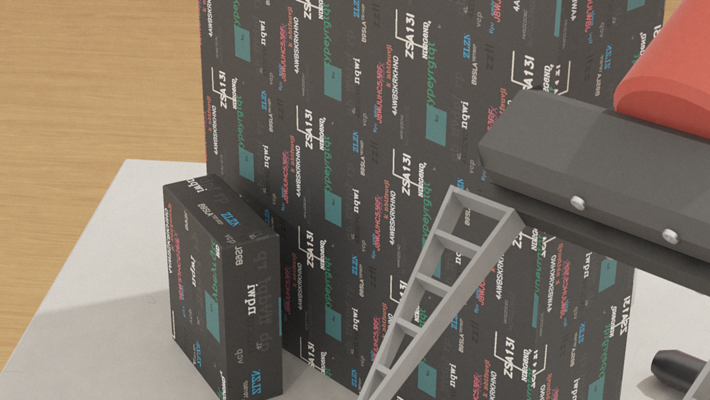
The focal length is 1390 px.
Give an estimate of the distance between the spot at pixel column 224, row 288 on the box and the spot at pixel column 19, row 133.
220 cm
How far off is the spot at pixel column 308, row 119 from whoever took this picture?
58.2 cm
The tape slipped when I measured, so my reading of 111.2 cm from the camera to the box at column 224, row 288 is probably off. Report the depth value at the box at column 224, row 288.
58 cm
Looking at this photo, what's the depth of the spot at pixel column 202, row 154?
261 cm
